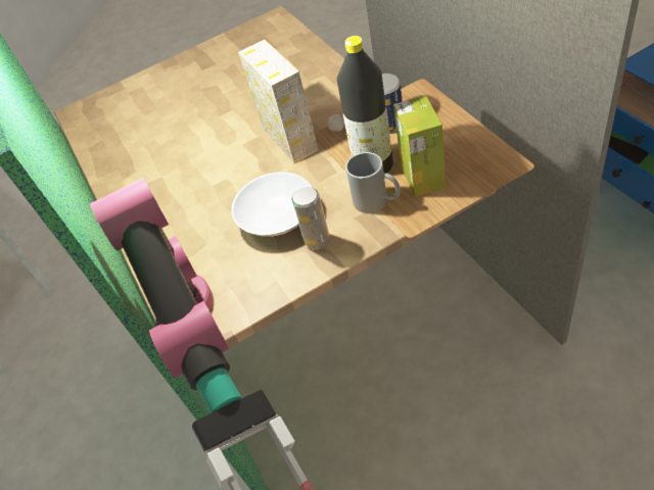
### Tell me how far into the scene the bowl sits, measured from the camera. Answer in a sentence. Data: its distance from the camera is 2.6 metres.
Relative to the camera, the bowl sits at a depth of 2.6 metres.

